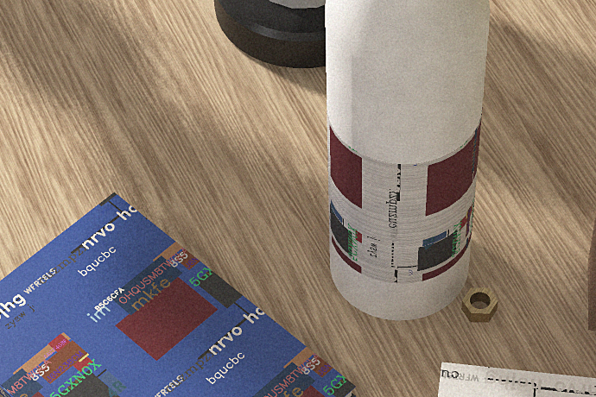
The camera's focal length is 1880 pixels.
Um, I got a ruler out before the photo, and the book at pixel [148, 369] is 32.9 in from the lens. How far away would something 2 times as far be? 65.8 in
